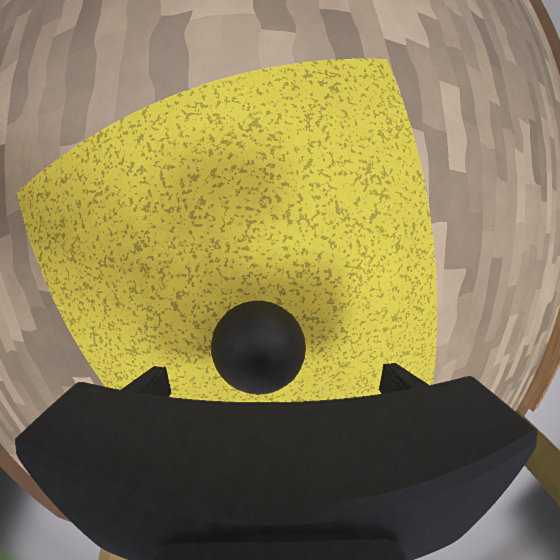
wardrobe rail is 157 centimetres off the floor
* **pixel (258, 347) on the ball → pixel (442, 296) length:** 18 centimetres
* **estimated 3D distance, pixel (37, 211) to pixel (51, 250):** 3 centimetres
